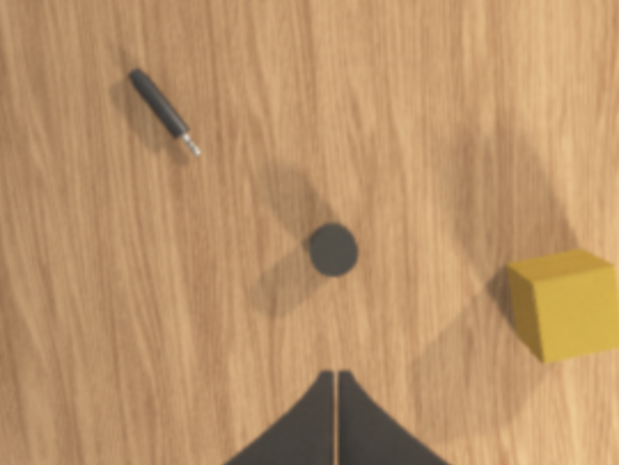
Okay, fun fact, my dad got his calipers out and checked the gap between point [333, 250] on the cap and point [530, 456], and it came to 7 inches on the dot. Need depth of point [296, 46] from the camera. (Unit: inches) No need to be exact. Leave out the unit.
14
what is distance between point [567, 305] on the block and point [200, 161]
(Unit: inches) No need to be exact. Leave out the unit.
8
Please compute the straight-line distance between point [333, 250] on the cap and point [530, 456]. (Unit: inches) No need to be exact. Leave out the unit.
7
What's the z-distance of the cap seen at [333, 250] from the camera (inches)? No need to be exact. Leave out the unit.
14
